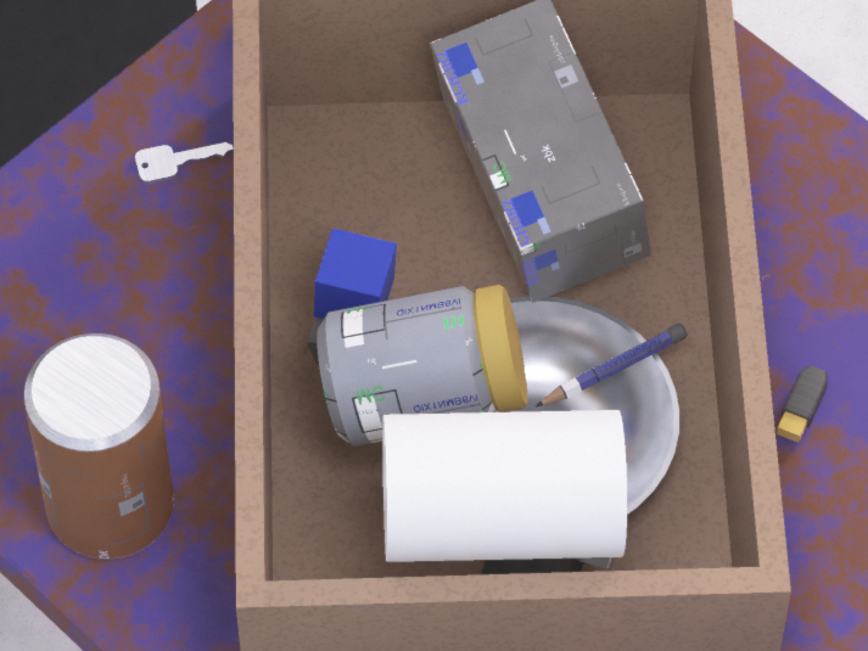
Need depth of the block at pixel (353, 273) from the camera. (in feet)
About 5.9 feet.

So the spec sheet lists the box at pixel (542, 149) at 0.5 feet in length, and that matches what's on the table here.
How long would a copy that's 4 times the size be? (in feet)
That would be 2 feet.

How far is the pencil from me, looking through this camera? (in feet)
That's 6.4 feet.

